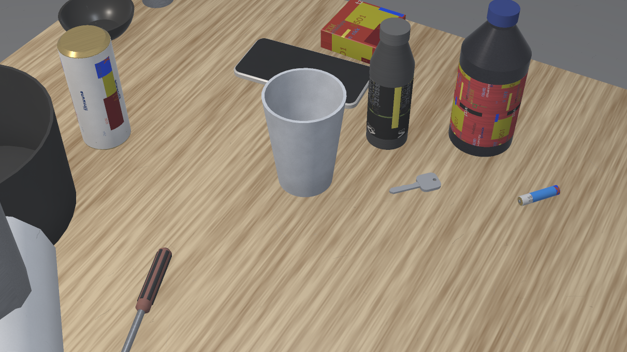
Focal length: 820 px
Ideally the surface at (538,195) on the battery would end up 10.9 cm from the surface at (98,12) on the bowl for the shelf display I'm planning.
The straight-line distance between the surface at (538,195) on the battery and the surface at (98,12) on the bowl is 60.5 cm.
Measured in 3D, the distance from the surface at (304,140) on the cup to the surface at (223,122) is 18.1 cm.
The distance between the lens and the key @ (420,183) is 85.4 cm.
